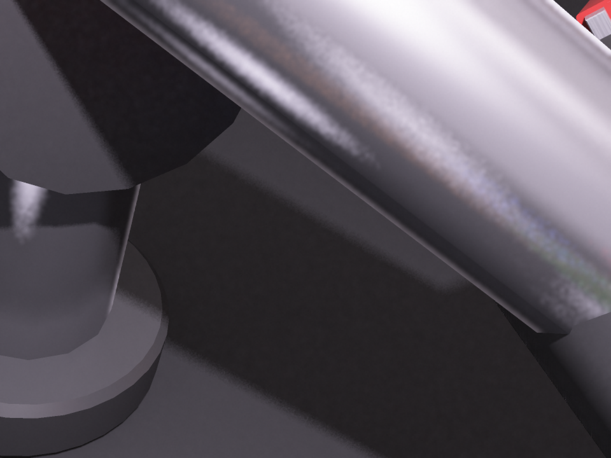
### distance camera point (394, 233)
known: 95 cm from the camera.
95 cm

